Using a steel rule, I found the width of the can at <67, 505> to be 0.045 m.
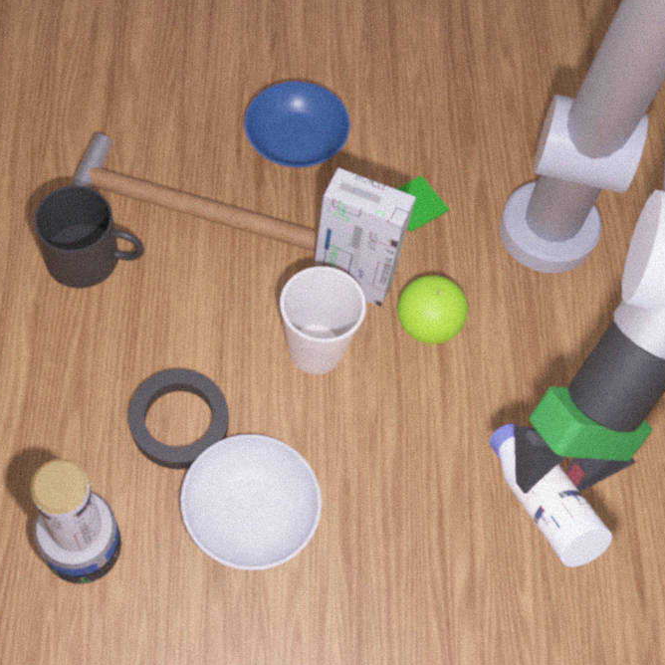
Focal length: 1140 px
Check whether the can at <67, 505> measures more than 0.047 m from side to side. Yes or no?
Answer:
no
